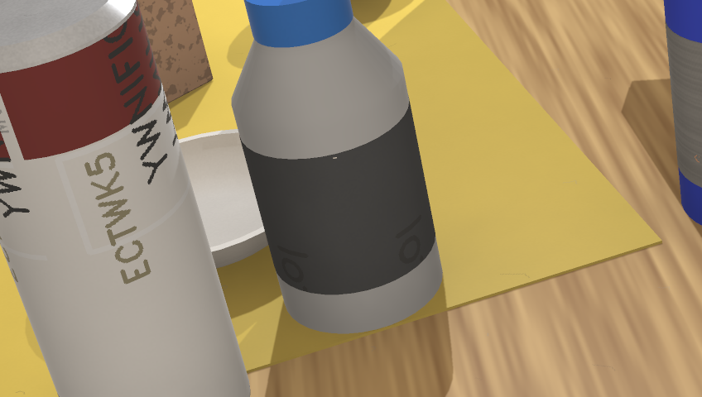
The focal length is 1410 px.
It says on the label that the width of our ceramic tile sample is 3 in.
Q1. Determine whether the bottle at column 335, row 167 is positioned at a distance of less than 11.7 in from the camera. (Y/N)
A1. N

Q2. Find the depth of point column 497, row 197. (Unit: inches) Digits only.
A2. 19.2

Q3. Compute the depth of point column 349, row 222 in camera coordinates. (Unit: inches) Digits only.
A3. 16.4

